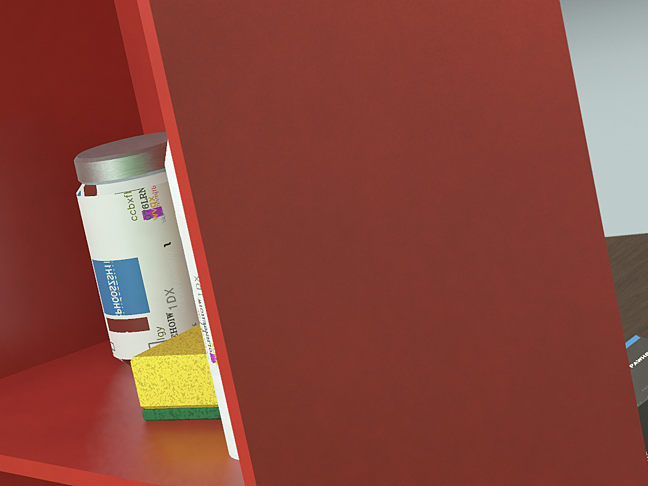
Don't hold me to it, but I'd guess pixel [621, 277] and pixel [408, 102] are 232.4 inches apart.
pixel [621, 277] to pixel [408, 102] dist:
197.5 inches
